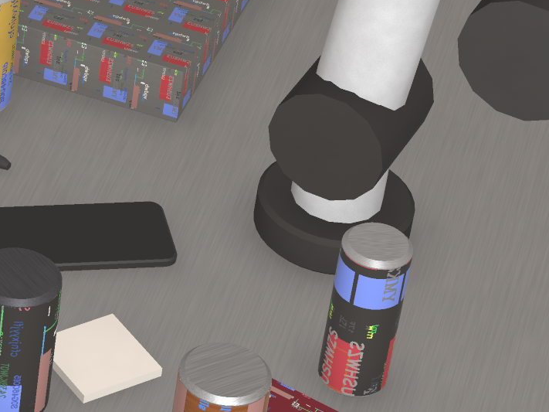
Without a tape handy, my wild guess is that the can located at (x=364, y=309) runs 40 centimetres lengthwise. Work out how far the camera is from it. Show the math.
Real size ≈ 14.0 cm
Opposite edges: (347, 396), (382, 223)
Size in the image = √((382 - 347)² + (396 - 223)²) = 177 px
Focal length ≈ 3050 px
Depth = focal length × real size / size in the image = 3050 × 14.0 / 177 = 241.2 cm
